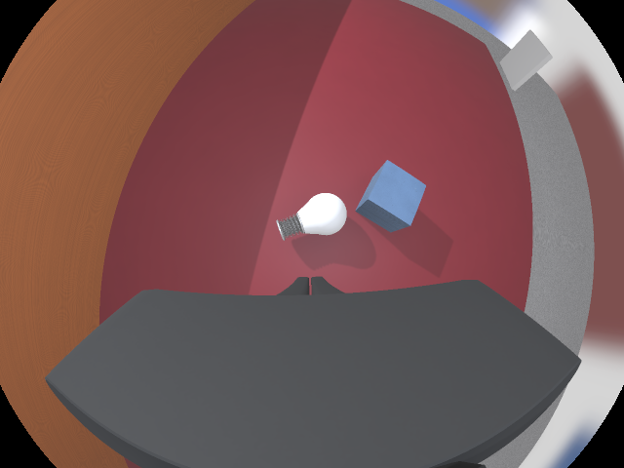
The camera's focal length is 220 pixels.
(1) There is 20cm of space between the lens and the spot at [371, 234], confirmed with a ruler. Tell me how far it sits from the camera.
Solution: 20cm.
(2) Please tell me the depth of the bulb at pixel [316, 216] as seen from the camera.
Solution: 16.6cm.
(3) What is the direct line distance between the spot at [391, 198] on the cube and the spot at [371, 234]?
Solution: 4.8cm.
